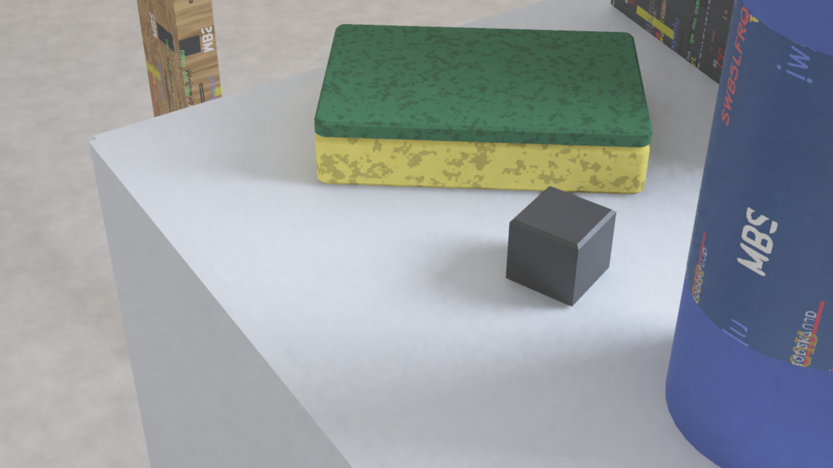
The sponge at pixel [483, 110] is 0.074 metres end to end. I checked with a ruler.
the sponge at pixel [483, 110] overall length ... 0.074 metres
